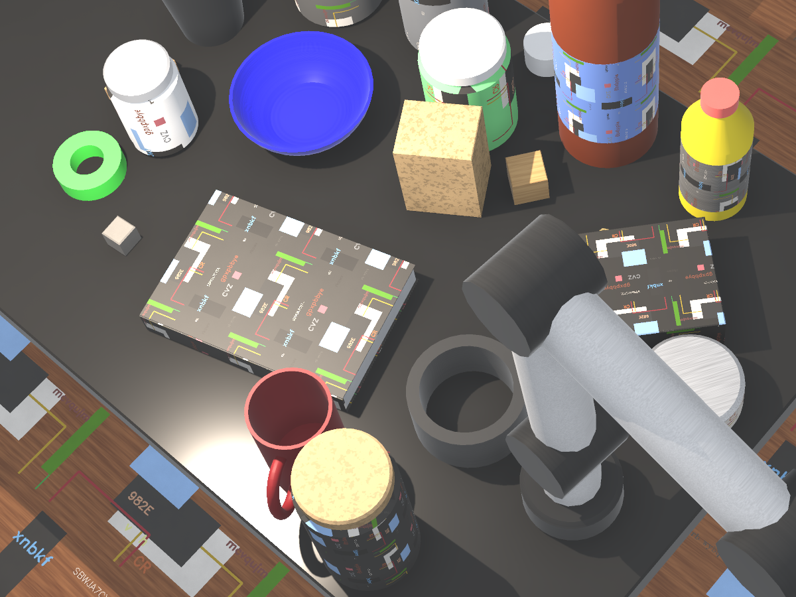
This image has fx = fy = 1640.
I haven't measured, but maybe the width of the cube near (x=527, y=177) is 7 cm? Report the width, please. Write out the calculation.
Depth ≈ 141.1 cm
Opposite edges: (508, 181), (546, 173)
Size in pixels = √((546 - 508)² + (181 - 173)²) = 39 px
Physical size = depth · size in pixels / focal length = 141.1 · 39 / 1640 = 3.4 cm
